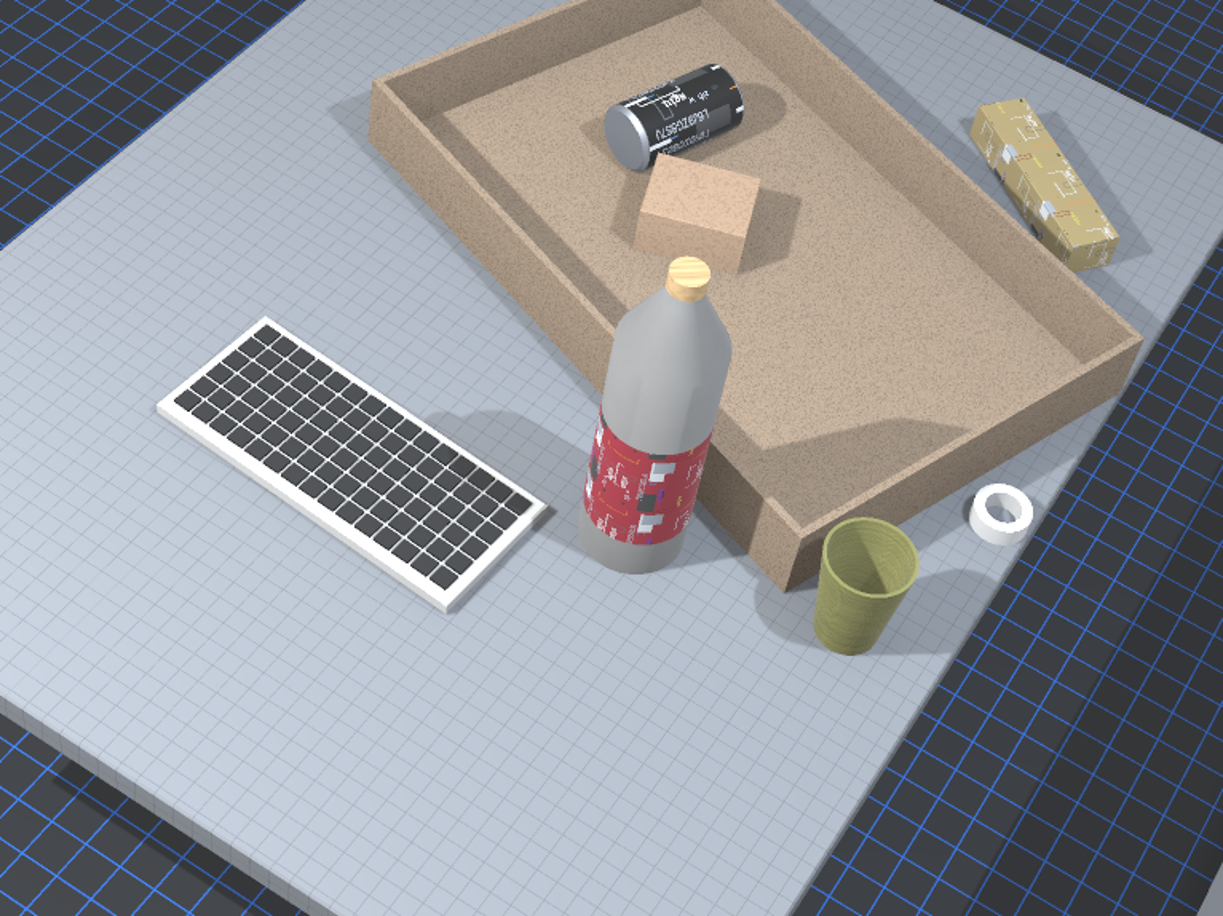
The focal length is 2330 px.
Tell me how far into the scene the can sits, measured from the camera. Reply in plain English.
7 feet, roughly.
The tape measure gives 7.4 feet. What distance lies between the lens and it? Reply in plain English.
It's 7.4 feet away.
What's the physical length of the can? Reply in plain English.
0.5 feet end to end.
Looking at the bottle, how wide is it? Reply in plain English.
0.3 feet
